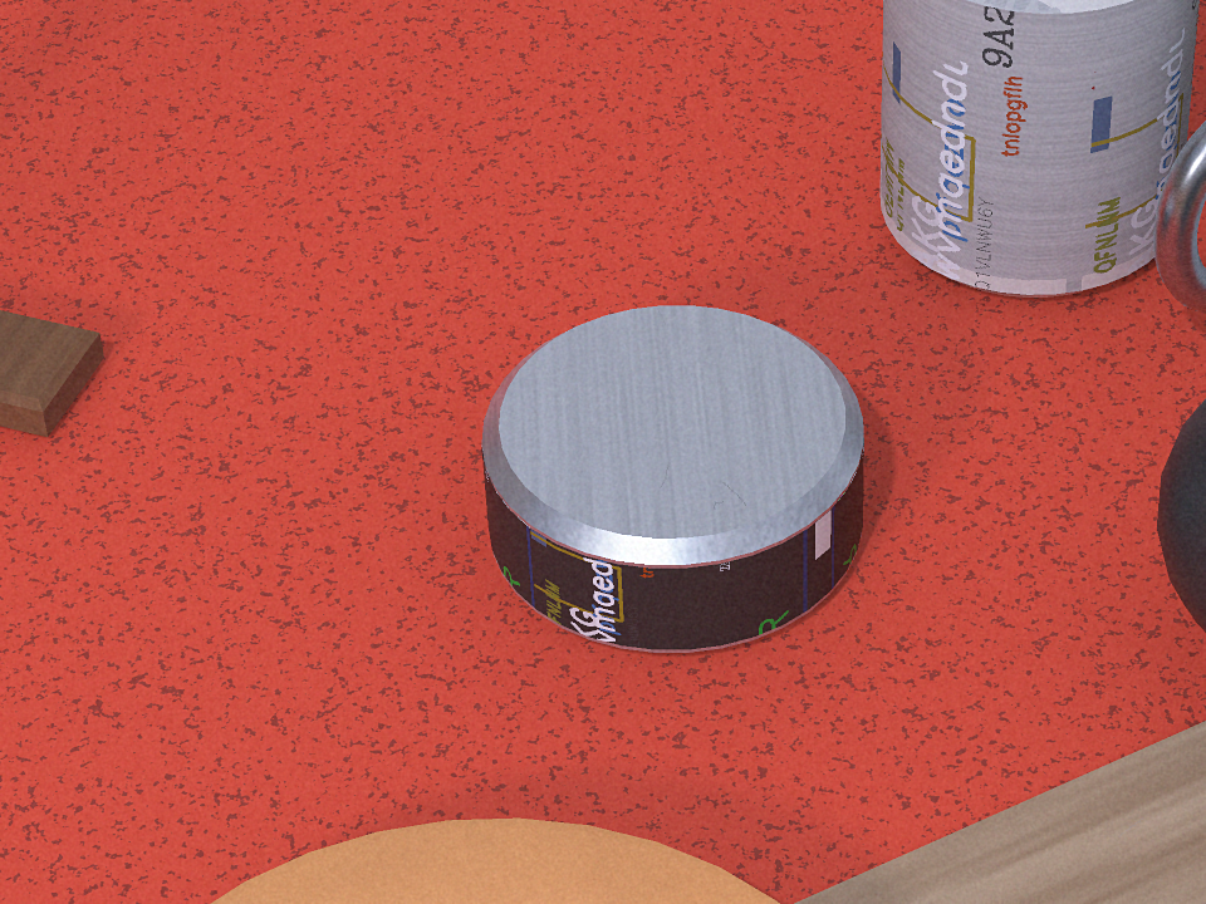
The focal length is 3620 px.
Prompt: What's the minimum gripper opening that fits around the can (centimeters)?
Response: 8.3 cm or so.

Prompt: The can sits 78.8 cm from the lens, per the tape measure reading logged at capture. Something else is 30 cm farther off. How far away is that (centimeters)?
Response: That would be 108.8 cm.

